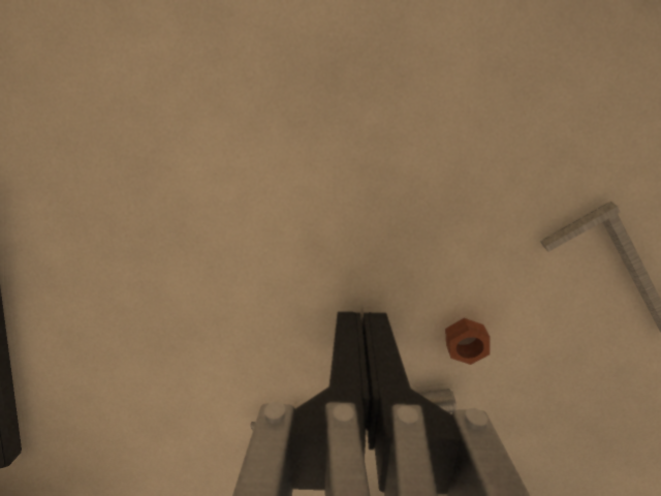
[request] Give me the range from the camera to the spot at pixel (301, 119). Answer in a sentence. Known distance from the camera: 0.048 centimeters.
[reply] It looks closer to 9.5 centimeters, so I'd double-check that 0.048 centimeters.
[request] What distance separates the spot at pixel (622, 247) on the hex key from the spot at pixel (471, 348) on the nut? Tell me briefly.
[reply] Just about 5.4 centimeters.
